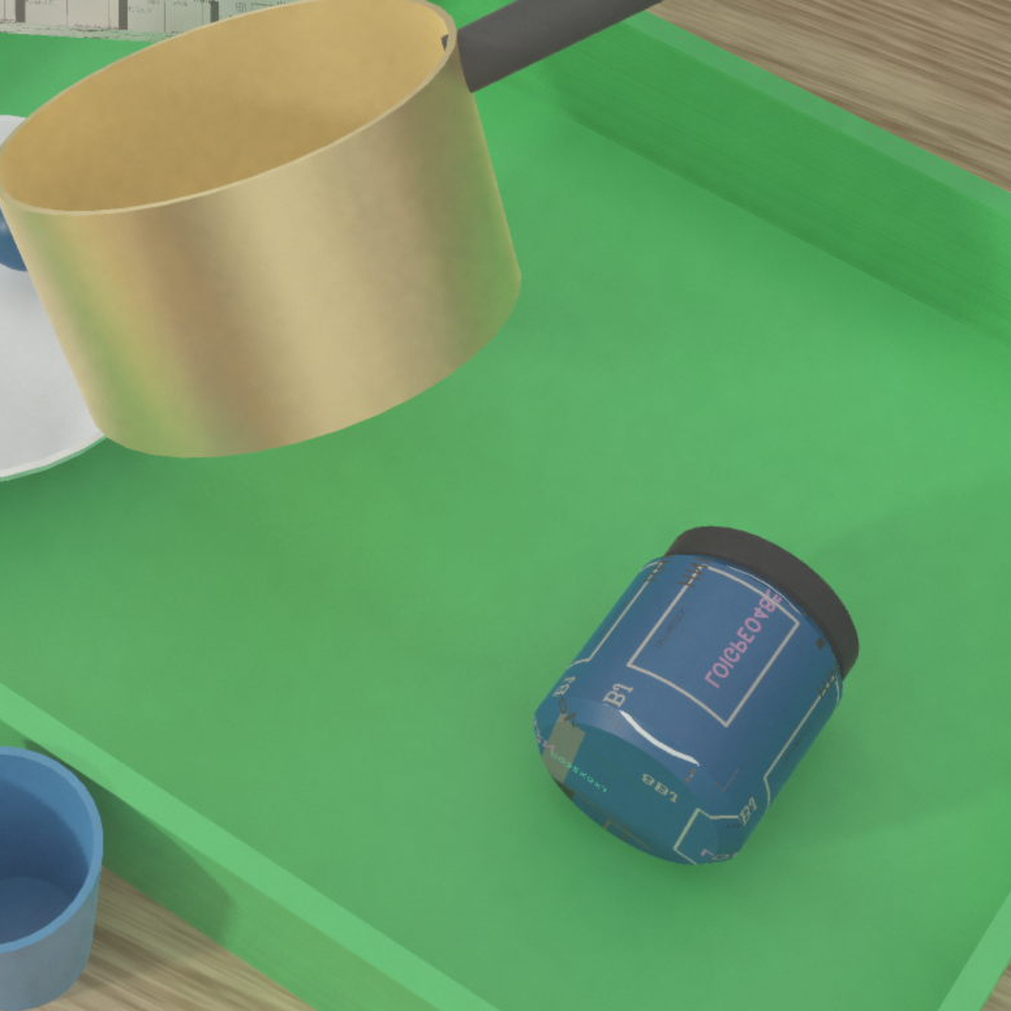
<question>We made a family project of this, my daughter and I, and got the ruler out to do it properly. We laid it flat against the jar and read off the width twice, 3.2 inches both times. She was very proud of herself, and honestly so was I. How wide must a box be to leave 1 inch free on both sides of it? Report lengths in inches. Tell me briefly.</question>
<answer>That comes to 5.2 inches.</answer>
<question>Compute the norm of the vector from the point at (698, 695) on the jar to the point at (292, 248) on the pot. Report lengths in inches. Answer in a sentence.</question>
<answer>The 3D distance between the point at (698, 695) on the jar and the point at (292, 248) on the pot comes to 7.8 inches.</answer>
